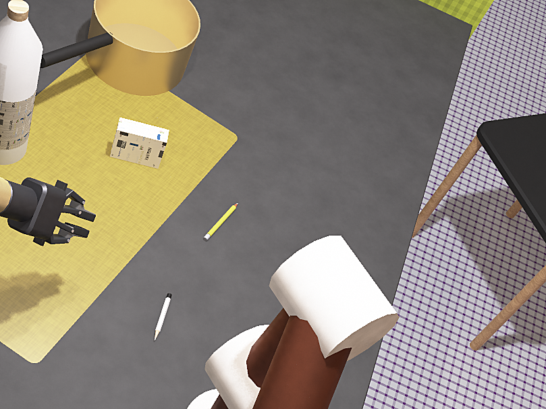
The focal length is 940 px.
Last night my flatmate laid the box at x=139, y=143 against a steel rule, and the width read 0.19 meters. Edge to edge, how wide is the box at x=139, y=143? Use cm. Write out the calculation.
Physical span ≈ 19.0 cm (your figure)
There's nothing to calculate: the width is 19.0 cm.
